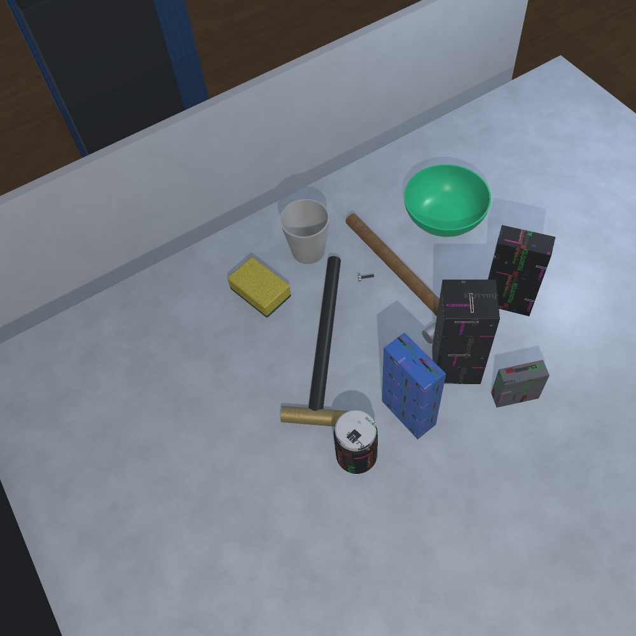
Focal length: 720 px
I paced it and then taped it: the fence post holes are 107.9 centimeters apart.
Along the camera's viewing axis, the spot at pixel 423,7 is 147.5 centimeters out.
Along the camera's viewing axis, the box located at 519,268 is 116.6 centimeters out.
